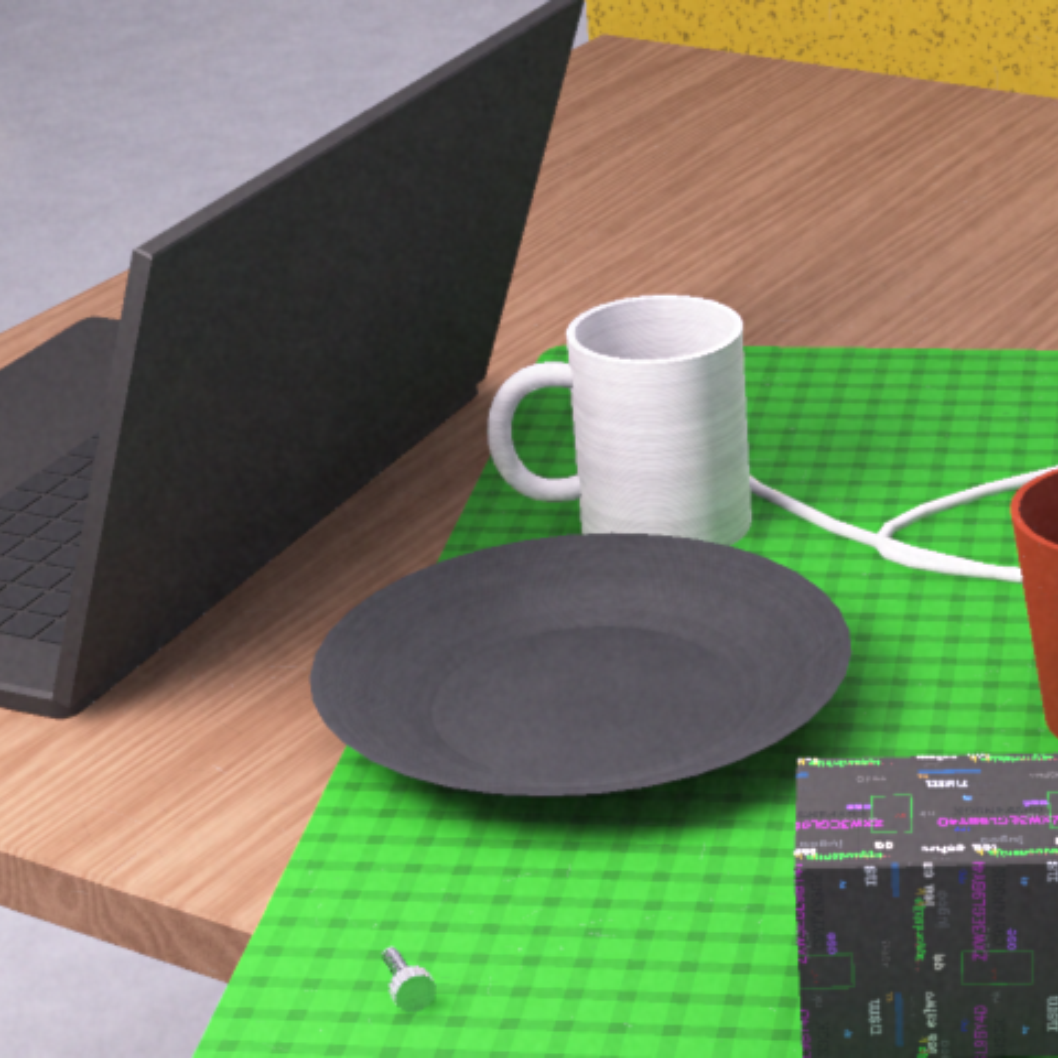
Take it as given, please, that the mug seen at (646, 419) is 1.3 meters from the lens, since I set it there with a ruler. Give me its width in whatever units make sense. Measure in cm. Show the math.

Depth ≈ 130.0 cm (from the question)
Edges: (490, 420), (746, 420)
Size in the image = 746 − 490 = 256 px
Focal length ≈ 2970 px
True size = depth × size in the image / focal length = 130.0 × 256 / 2970 = 11.2 cm
